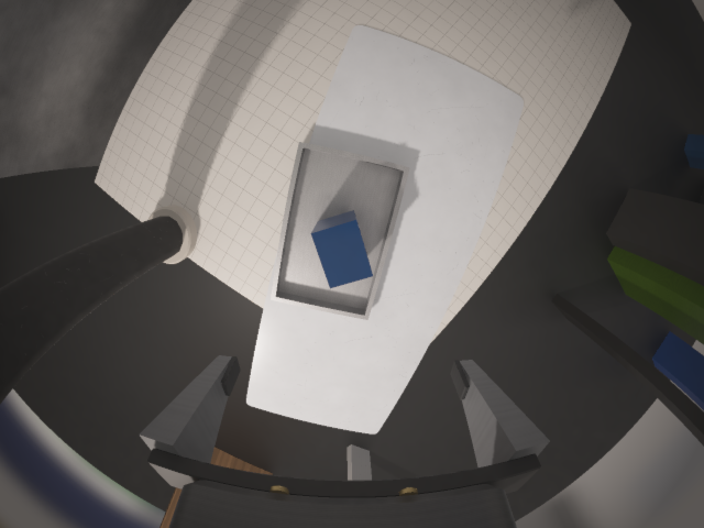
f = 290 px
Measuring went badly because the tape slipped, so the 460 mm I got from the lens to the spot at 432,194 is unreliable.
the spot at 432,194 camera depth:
381 mm
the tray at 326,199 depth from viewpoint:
378 mm
